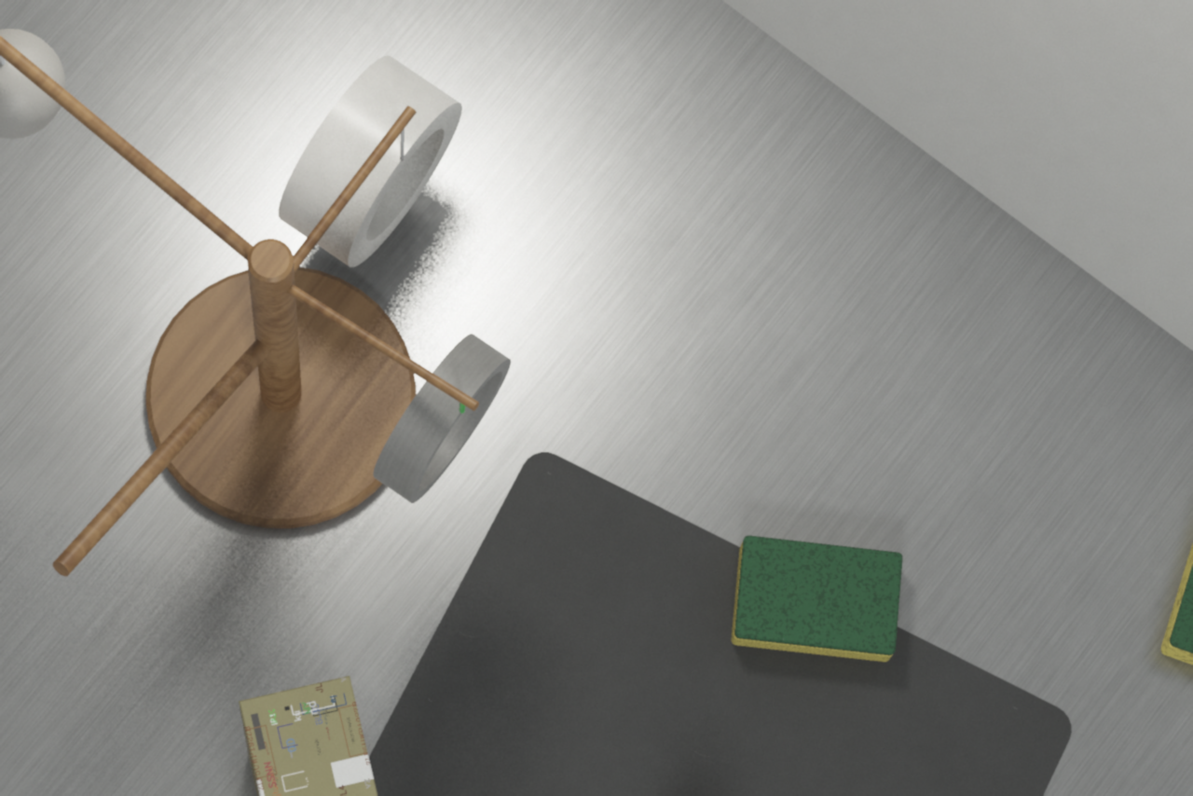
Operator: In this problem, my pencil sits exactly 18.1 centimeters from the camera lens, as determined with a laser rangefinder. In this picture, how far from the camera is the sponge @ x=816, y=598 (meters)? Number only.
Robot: 2.07
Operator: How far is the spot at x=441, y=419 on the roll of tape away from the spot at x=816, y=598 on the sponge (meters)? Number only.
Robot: 0.31
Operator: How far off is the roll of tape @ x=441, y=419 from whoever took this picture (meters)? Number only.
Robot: 1.86
